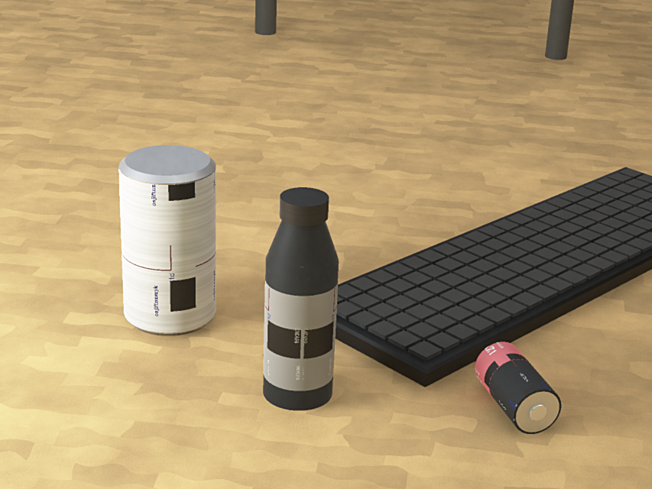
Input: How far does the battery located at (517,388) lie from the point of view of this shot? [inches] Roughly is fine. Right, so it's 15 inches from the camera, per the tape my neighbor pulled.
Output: 15 inches.
